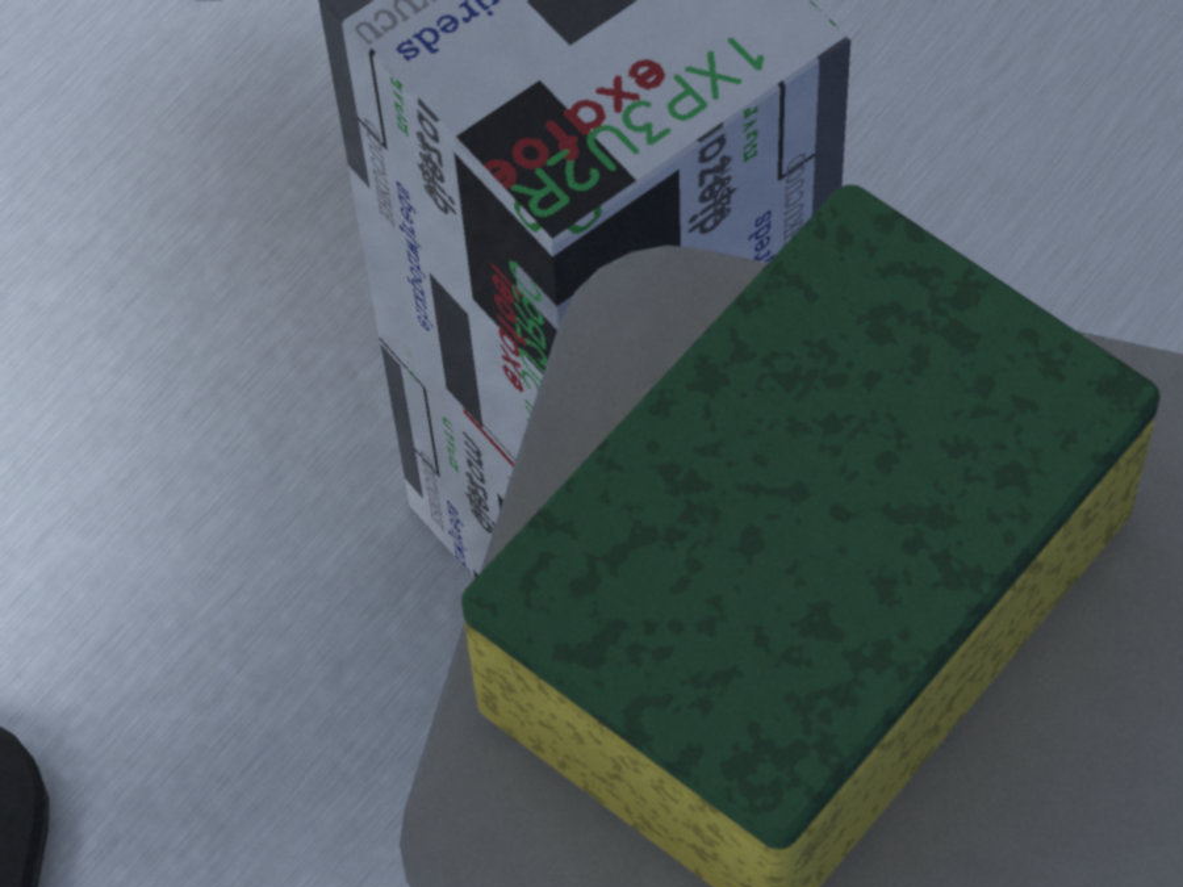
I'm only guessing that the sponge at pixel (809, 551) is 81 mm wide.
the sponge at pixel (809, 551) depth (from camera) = 474 mm
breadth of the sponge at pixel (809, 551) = 68 mm
